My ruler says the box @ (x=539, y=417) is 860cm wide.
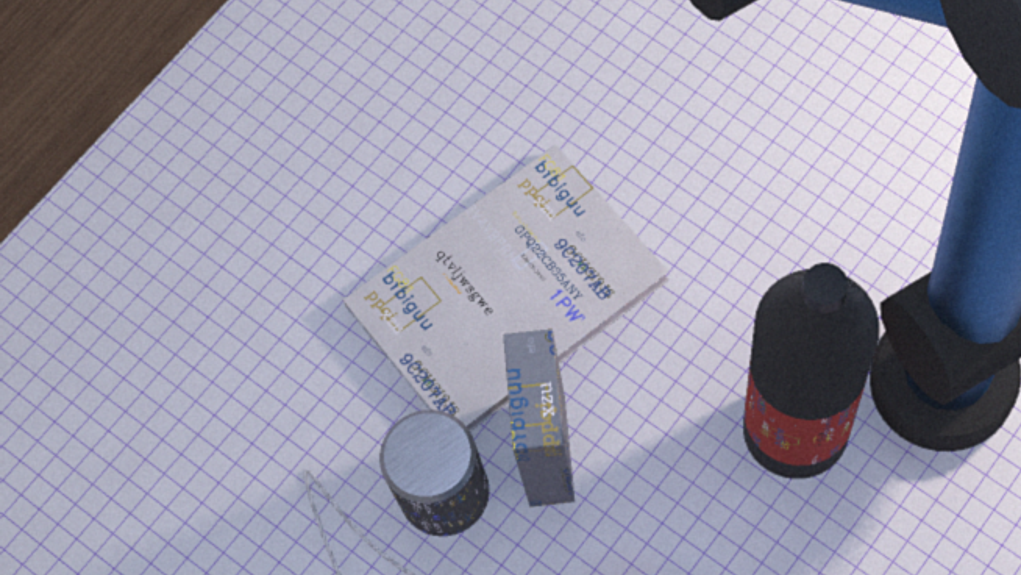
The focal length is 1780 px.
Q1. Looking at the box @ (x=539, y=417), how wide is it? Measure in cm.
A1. I think there's been a mix-up: it looks like 4cm, not 860cm.

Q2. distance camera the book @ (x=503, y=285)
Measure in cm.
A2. About 149cm.

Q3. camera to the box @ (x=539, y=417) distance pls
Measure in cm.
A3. About 130cm.

